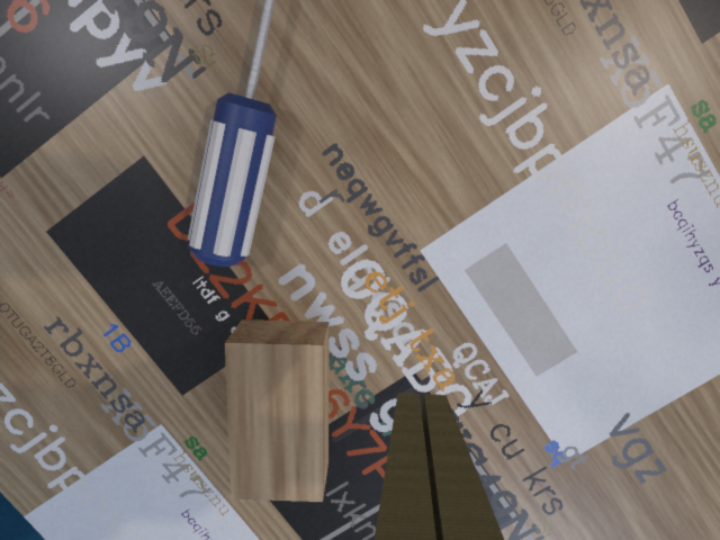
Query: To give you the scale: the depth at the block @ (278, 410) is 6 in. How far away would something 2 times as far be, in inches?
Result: 12 in
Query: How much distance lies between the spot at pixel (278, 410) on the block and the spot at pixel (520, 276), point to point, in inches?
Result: 3.2 in
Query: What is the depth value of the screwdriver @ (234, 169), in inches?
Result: 5.5 in
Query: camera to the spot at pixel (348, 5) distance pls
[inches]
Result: 5.8 in
